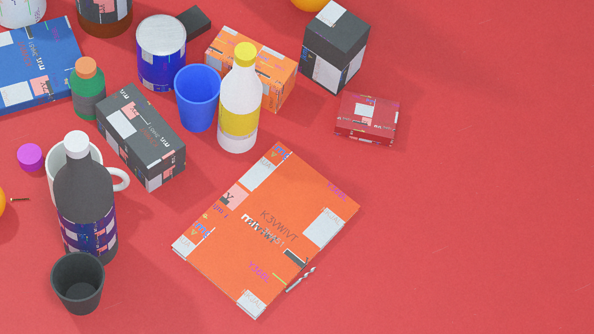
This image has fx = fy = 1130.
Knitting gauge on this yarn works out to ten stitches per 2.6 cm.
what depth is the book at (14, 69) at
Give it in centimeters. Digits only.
171
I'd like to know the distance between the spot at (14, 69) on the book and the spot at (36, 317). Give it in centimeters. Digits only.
40
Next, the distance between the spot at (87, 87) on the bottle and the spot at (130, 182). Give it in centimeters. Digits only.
15
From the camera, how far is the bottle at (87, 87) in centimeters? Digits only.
163
